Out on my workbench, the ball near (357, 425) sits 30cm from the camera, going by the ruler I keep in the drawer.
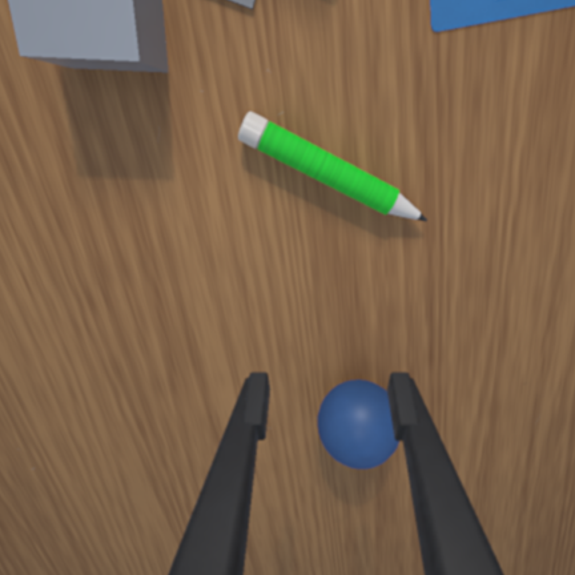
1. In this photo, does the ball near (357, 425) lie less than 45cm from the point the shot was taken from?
Yes.
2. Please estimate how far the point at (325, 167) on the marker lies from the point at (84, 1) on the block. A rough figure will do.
Roughly 16cm.
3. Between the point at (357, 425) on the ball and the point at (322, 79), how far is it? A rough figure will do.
Roughly 25cm.
